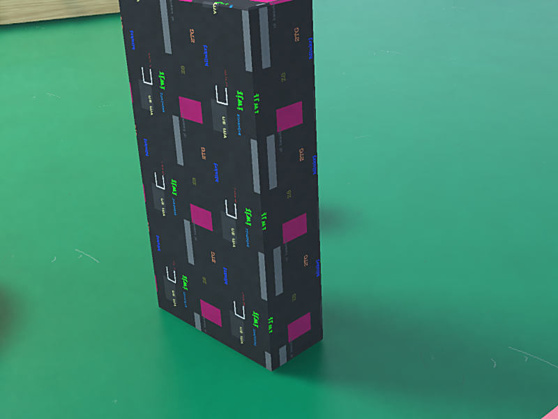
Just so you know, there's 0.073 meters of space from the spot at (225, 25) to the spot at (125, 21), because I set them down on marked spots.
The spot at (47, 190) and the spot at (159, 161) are 0.244 meters apart.
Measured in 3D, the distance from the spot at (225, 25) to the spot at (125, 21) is 0.073 meters.
